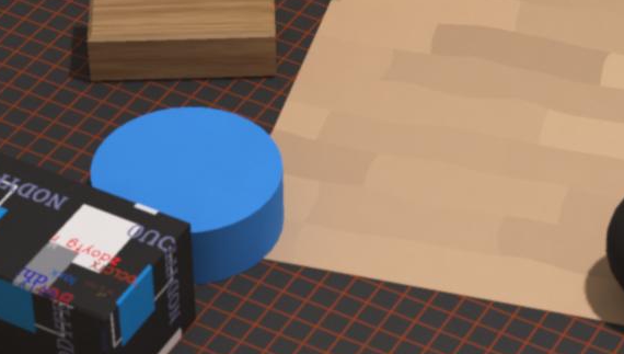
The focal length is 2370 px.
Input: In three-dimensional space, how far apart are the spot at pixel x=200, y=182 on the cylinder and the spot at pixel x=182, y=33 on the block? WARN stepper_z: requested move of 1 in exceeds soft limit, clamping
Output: 3 in
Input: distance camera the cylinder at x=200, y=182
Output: 27.9 in
